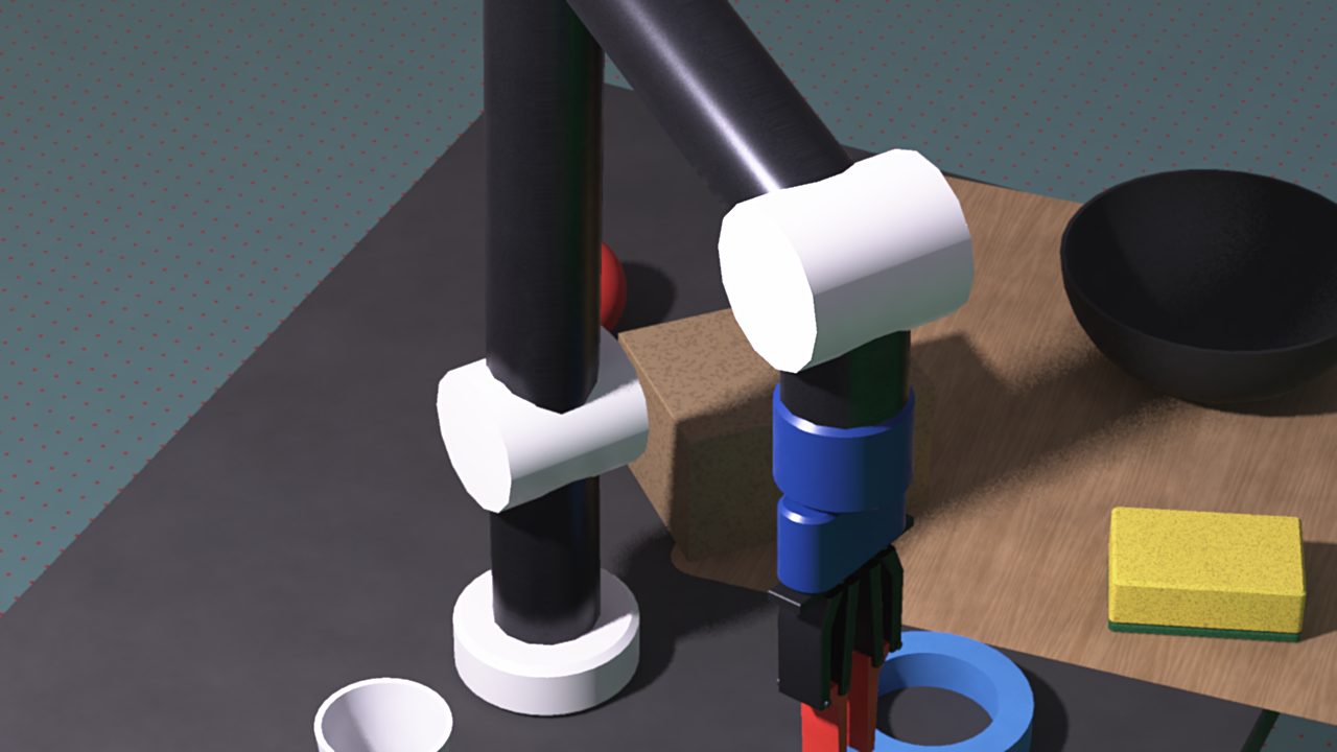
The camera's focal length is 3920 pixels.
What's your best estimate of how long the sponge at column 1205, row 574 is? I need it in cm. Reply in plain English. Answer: Around 11 centimetres, longest side.
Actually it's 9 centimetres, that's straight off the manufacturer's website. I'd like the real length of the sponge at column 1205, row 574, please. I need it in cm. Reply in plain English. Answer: According to the information above, 9 centimetres.
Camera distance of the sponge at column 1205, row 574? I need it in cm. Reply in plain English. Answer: It's 180 centimetres away.
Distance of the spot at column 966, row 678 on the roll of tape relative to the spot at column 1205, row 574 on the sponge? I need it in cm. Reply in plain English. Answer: 12 centimetres
